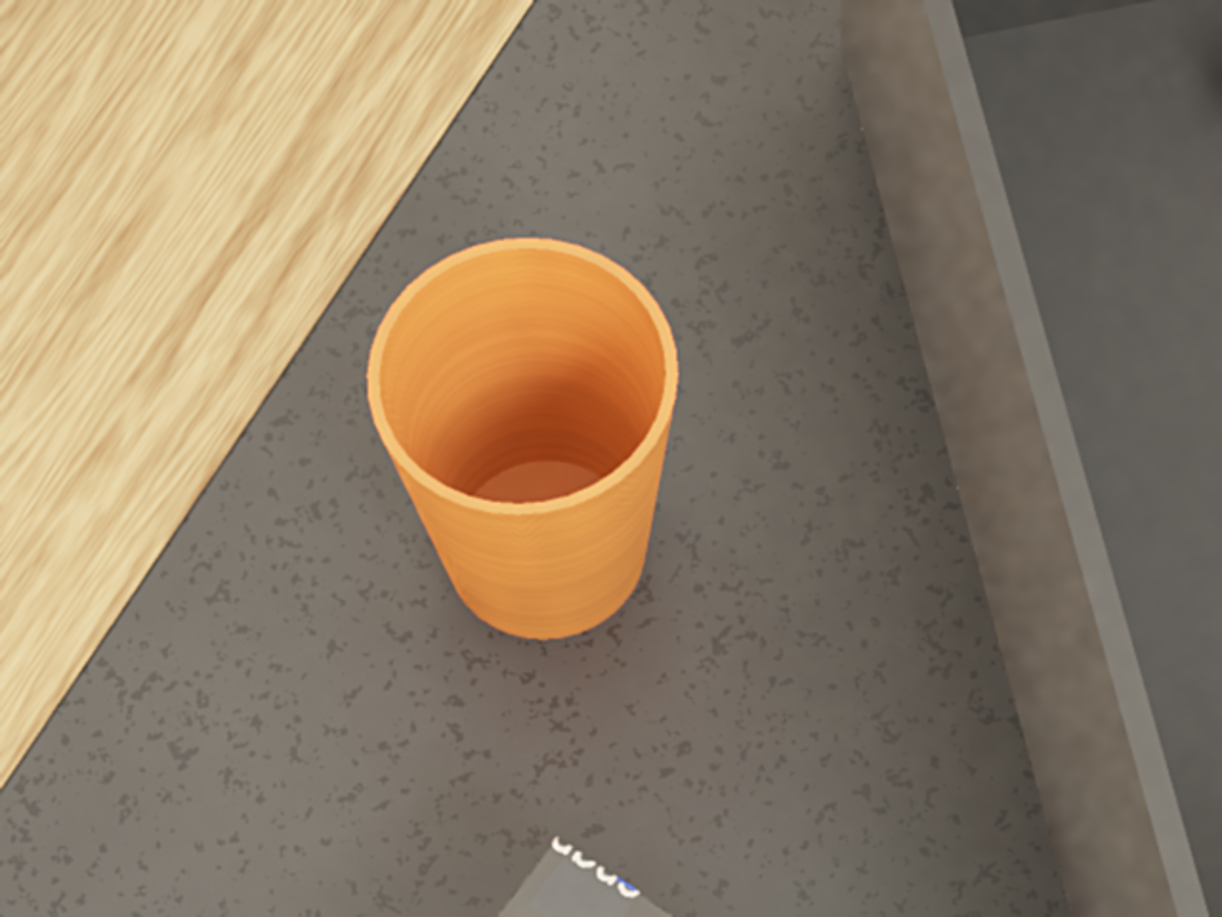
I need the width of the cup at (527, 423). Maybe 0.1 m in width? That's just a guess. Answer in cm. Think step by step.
Depth ≈ 111.6 cm
Endpoints: (412, 494), (674, 367)
Size in the image = √((674 − 412)² + (494 − 367)²) = 291 px
Focal length ≈ 4180 px
Physical size = depth × size in the image / focal length = 111.6 × 291 / 4180 = 7.8 cm
